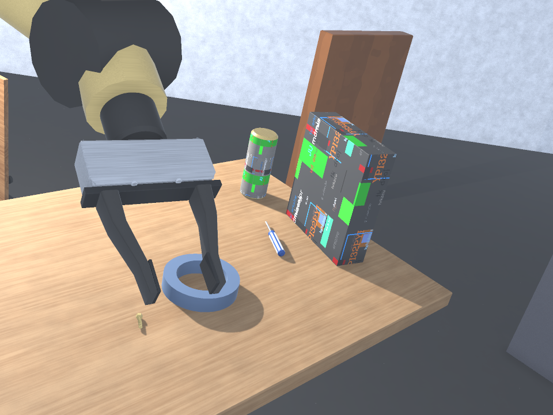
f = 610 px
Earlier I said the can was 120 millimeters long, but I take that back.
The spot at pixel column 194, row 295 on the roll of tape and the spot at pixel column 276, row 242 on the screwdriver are 236 millimeters apart.
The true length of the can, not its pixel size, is 140 millimeters.
